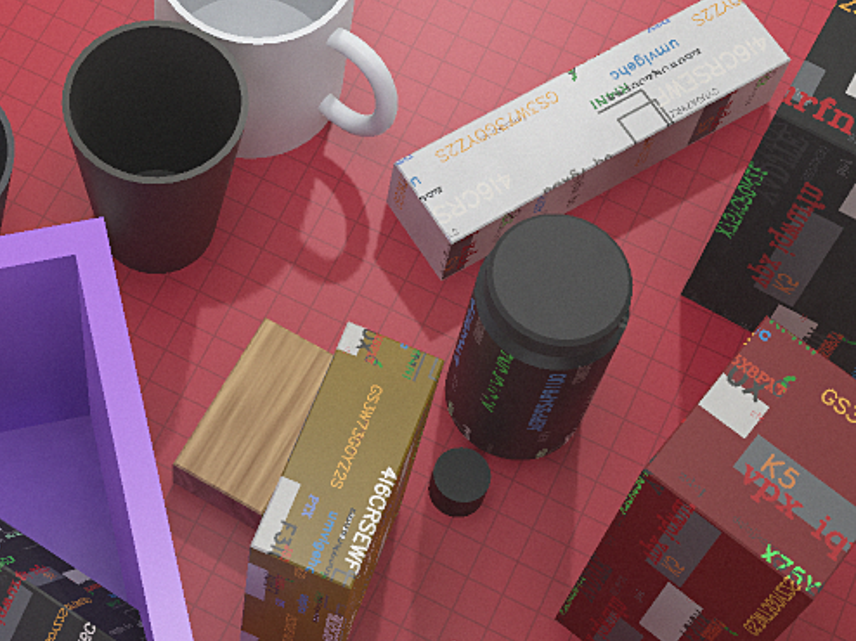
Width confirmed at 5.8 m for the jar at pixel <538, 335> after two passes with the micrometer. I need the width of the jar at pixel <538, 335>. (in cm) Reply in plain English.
About 5.8 centimeters, going by the photo. Is 5.8 m a typo?
